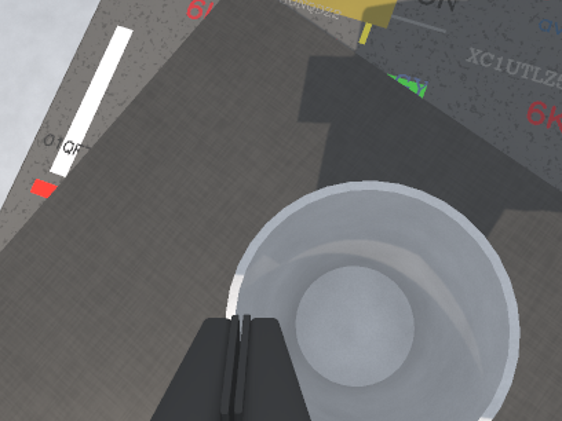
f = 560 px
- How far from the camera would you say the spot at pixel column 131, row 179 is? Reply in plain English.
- The spot at pixel column 131, row 179 has a depth from the camera of 29.9 centimeters.
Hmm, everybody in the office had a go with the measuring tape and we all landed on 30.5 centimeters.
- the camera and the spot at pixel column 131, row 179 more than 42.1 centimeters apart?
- No
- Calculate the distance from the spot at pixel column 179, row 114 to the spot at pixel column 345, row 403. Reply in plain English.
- The segment joining the spot at pixel column 179, row 114 and the spot at pixel column 345, row 403 has a length of 17.5 centimeters.
